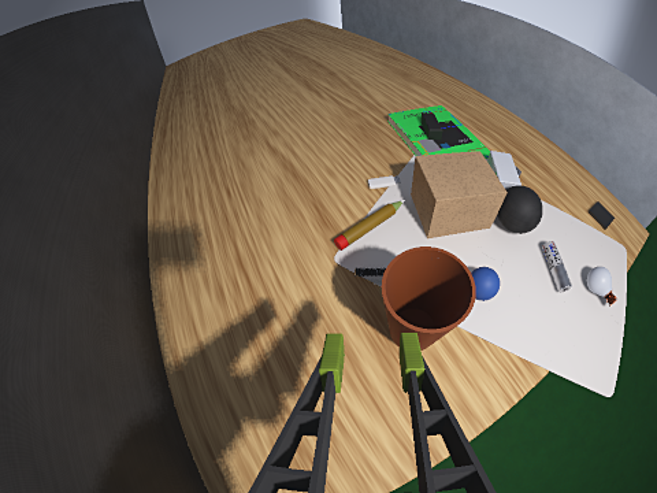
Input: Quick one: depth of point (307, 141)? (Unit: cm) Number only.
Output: 51.9
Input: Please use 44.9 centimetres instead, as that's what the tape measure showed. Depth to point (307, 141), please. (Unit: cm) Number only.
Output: 44.9
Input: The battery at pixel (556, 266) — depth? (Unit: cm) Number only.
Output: 25.1
